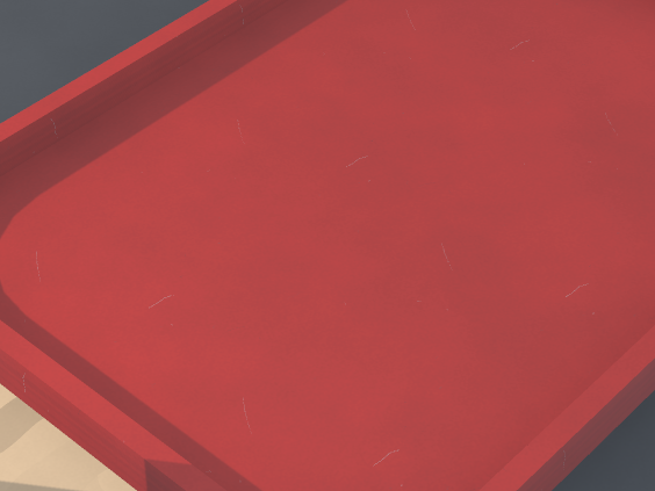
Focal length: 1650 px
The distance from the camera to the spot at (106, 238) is 44 centimeters.
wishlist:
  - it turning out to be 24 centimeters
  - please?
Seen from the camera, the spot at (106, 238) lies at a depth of 44 centimeters.
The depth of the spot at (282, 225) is 45 centimeters.
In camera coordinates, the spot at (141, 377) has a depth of 40 centimeters.
